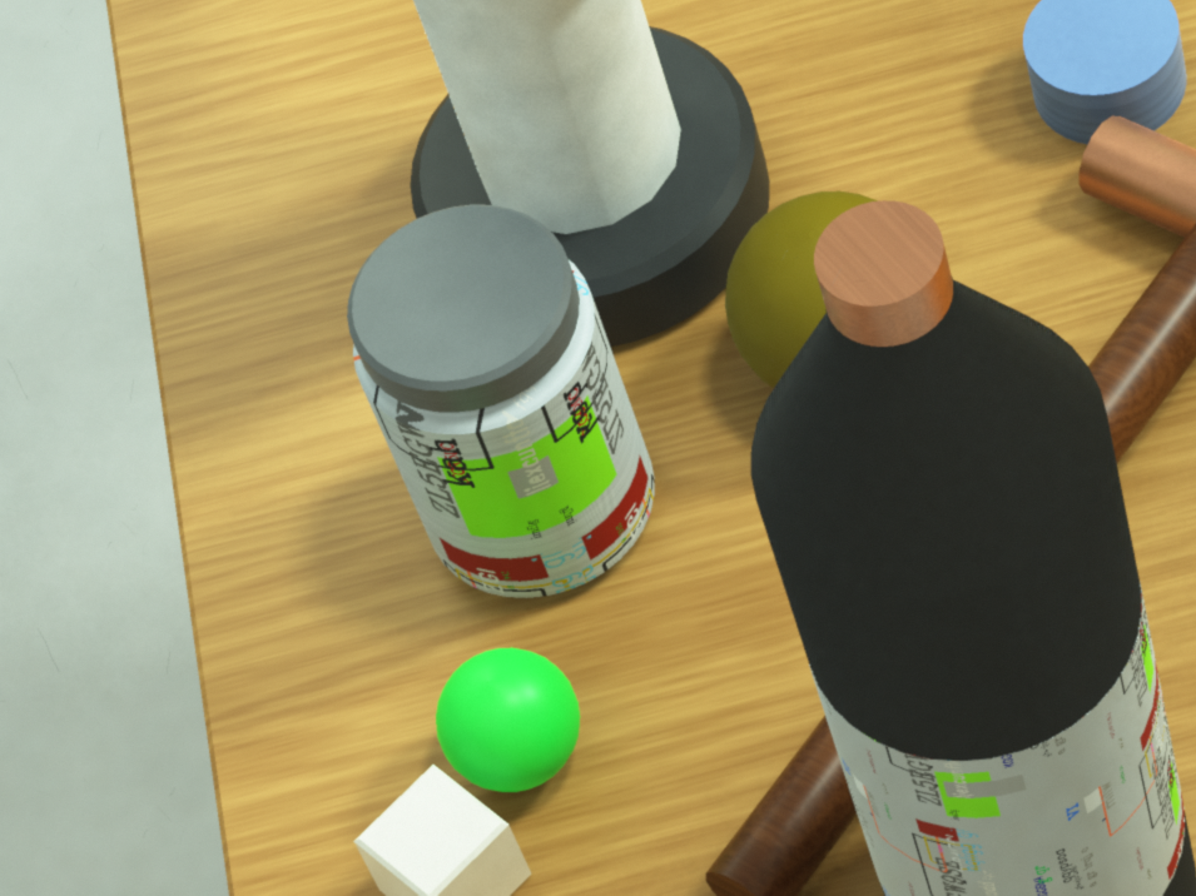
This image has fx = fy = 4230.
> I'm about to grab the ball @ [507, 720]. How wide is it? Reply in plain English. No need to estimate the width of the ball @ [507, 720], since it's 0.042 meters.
0.042 meters, going by the figure you gave.
